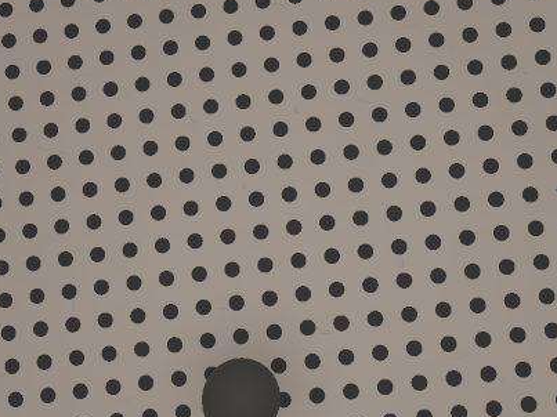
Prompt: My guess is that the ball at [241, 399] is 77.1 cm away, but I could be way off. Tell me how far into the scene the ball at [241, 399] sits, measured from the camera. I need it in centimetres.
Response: 21.9 cm

